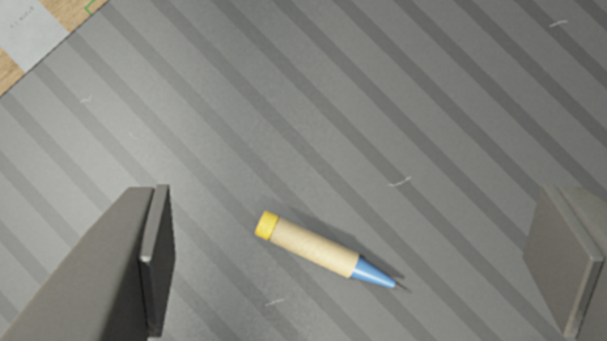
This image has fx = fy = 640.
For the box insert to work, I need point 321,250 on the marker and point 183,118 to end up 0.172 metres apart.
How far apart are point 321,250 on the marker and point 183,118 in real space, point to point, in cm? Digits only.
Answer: 12.5
